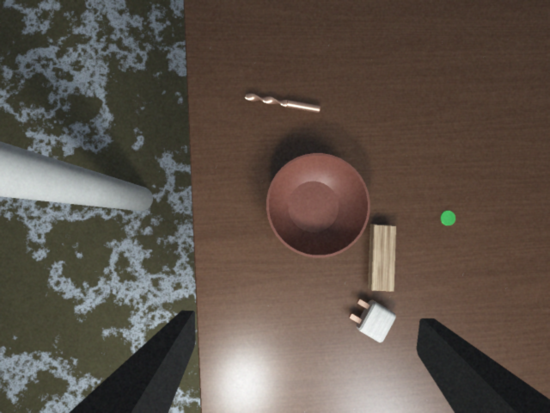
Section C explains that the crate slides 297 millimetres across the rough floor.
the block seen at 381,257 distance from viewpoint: 398 millimetres
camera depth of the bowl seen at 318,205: 410 millimetres
